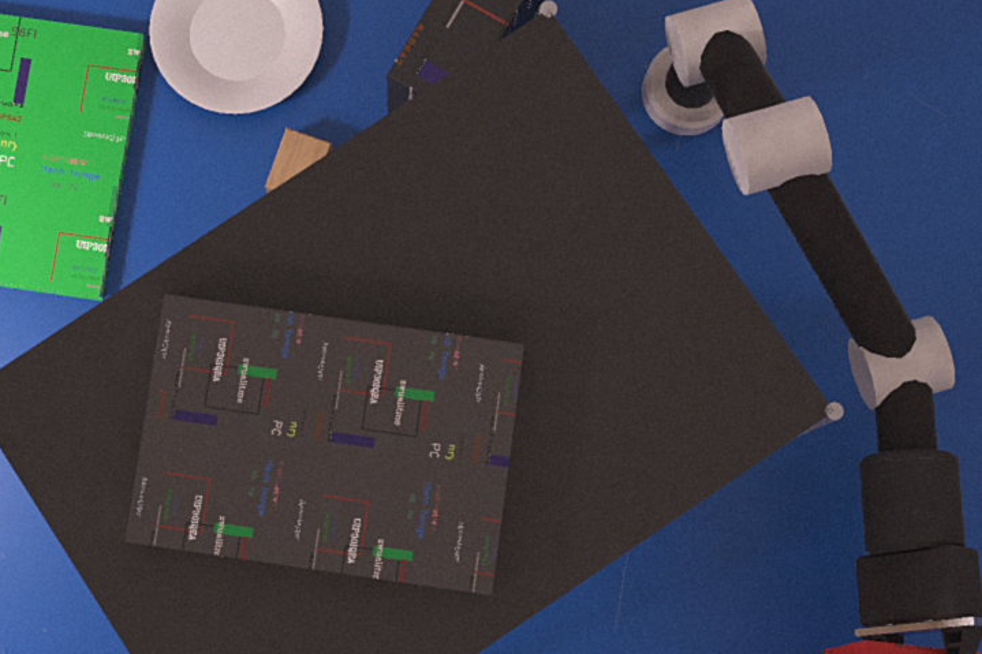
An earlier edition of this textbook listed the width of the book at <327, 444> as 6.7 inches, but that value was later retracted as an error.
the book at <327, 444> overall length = 7.8 inches
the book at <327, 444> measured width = 5.4 inches
